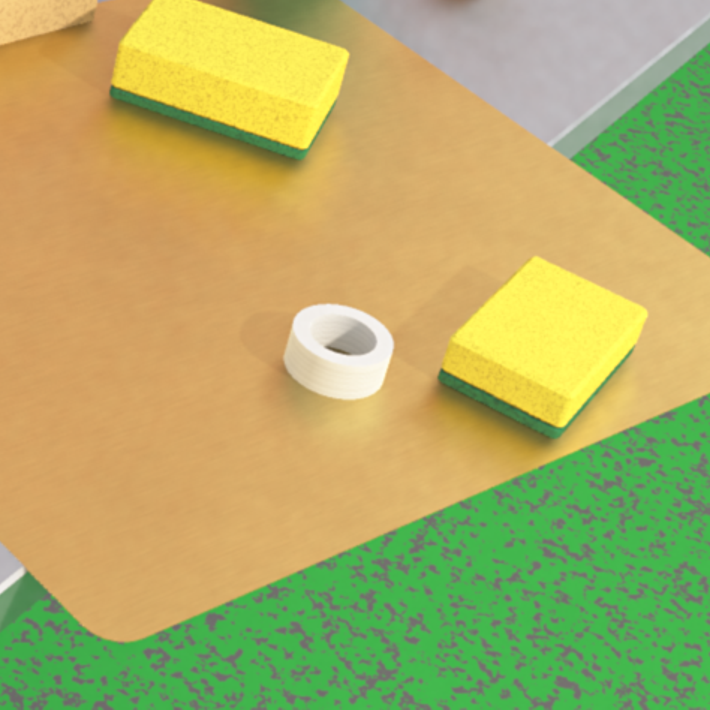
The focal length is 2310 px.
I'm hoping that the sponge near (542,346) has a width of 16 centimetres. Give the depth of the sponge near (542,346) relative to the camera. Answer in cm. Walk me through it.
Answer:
True span ≈ 7.0 cm
Edges: (475, 311), (609, 378)
Span in the image = sqrt((609 - 475)^2 + (378 - 311)^2) = 150 px
Depth = focal length * true span / span in the image = 2310 * 7.0 / 150 = 107.8 cm
